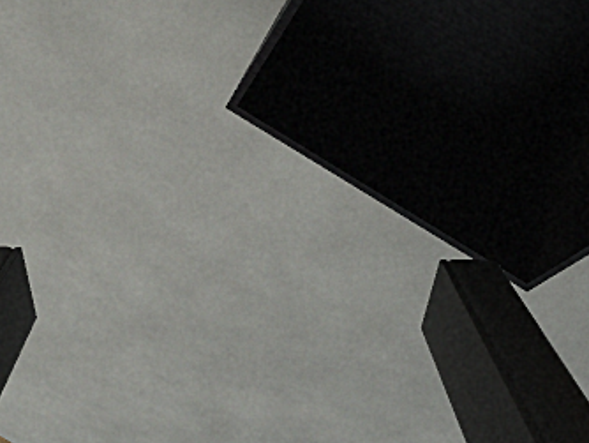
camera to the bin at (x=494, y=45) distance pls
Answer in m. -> 0.195 m.
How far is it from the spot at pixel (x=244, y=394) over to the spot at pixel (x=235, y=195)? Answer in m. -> 0.19 m.
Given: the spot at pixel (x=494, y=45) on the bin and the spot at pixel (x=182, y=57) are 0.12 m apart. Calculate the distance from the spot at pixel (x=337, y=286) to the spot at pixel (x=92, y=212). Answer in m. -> 0.143 m.
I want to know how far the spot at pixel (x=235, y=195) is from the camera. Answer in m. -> 0.26 m.
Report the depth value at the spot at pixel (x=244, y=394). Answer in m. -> 0.382 m.
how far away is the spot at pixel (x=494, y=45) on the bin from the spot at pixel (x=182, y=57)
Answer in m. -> 0.12 m.
